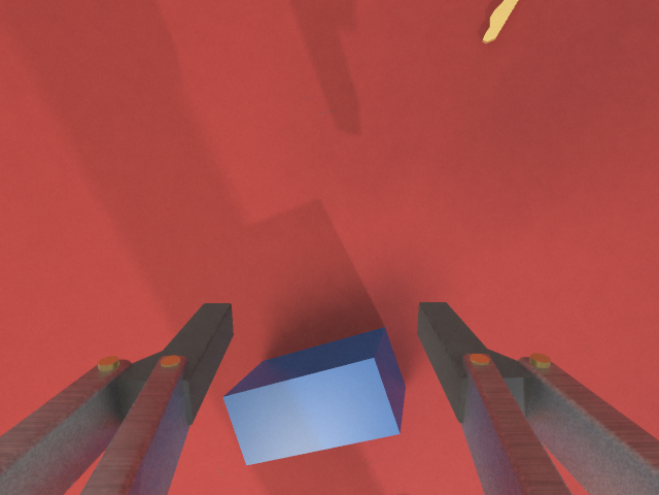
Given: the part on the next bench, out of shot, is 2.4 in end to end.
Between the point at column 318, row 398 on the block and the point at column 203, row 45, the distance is 7.4 in.
